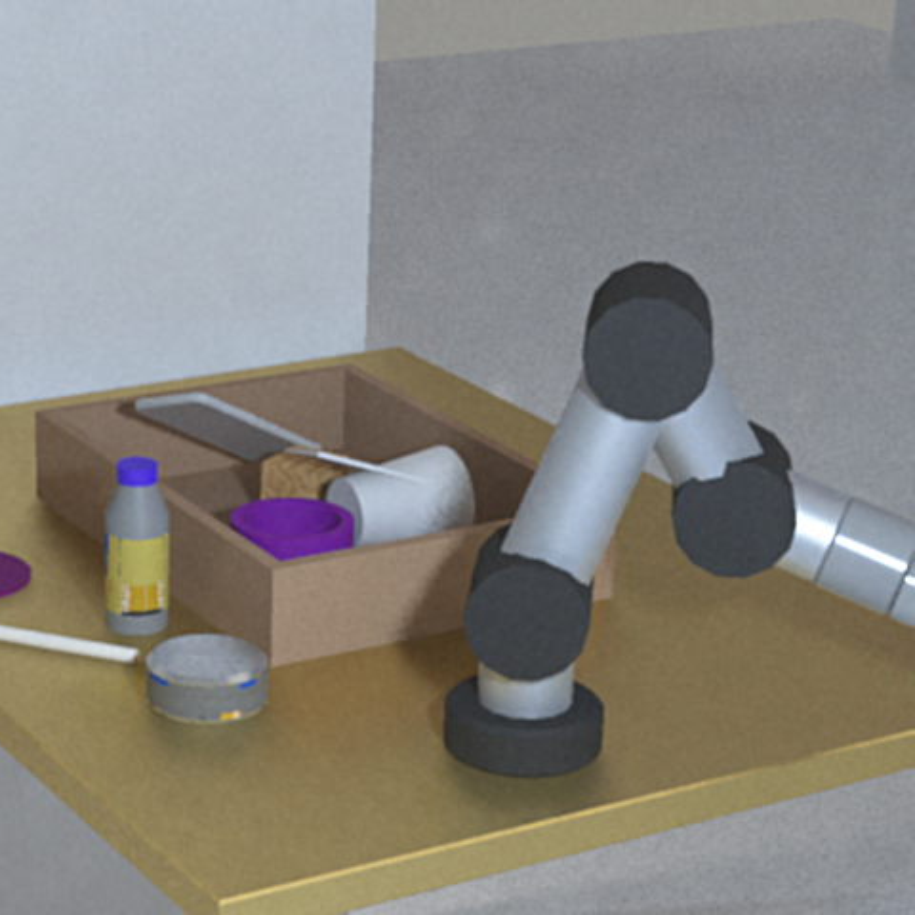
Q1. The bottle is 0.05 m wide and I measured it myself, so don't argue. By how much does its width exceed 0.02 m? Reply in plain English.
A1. That would be 0.03 m.

